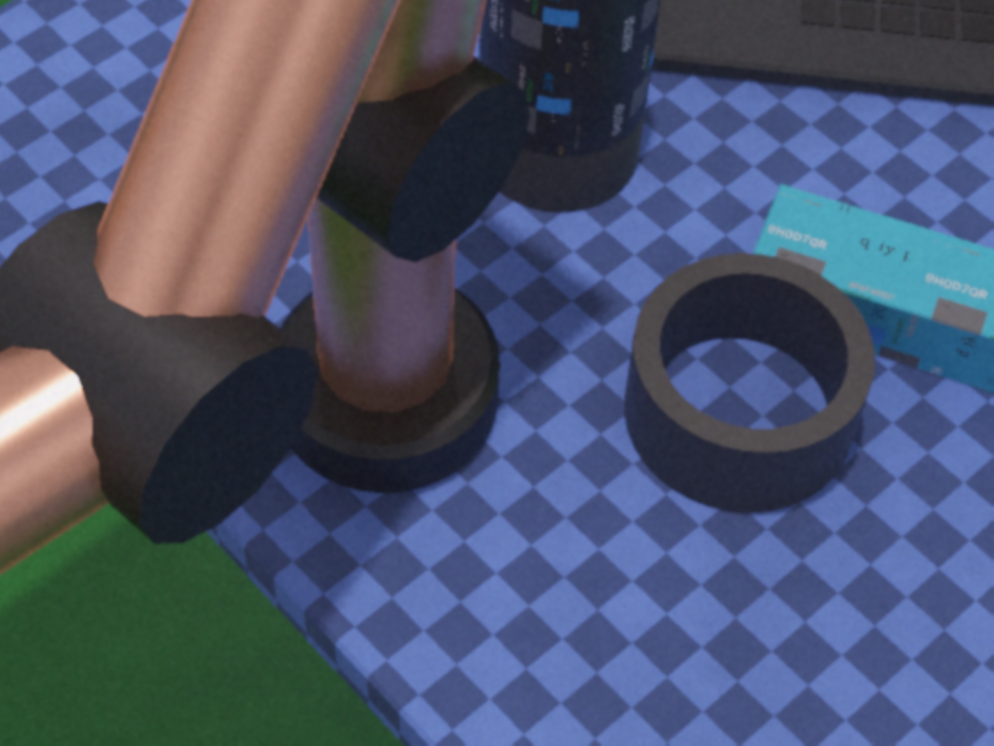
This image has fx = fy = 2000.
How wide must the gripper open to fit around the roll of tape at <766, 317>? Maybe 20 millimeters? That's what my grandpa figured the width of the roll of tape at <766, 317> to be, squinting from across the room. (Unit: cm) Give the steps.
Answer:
Depth ≈ 79.9 cm
Endpoints: (632, 354), (861, 411)
Size in the image = √((861 - 632)² + (411 - 354)²) = 236 px
Physical size = depth · size in the image / focal length = 79.9 · 236 / 2000 = 9.4 cm
